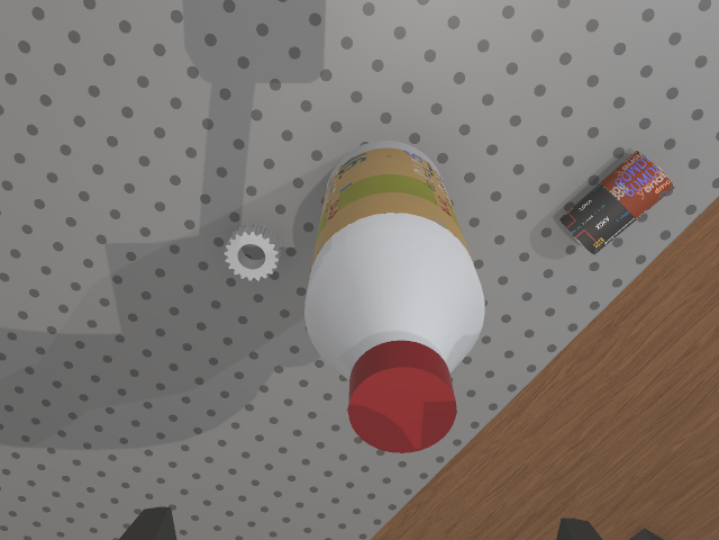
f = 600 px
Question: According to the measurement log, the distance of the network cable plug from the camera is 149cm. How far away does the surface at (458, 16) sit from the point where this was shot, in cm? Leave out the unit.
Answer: 28.1

